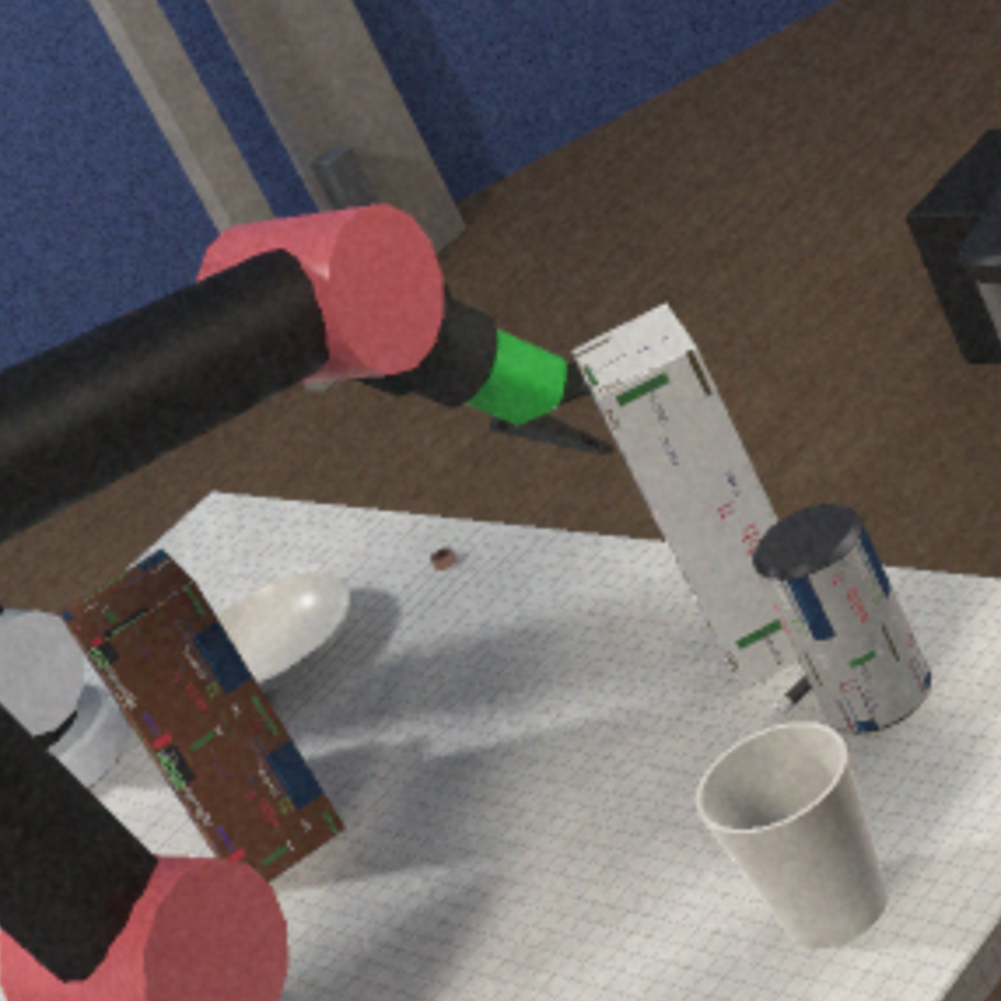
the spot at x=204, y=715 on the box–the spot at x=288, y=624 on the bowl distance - 0.31 metres.
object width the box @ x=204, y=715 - 0.07 metres.
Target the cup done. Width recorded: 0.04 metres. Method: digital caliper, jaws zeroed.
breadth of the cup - 0.04 metres.
